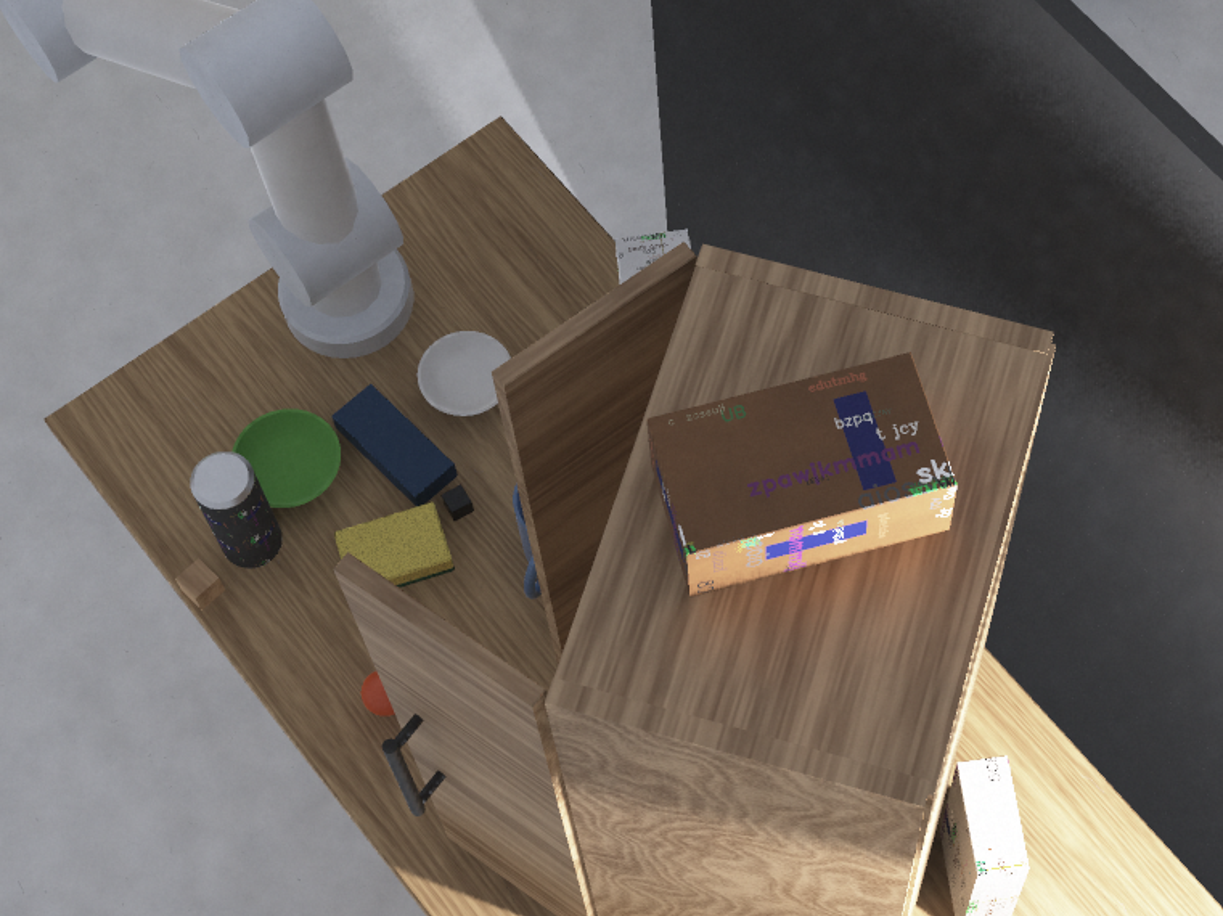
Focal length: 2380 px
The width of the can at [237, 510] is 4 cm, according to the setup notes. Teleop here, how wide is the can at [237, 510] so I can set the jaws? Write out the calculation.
Real span = 4.0 cm (as stated)
There's nothing to calculate: the width is 4.0 cm.
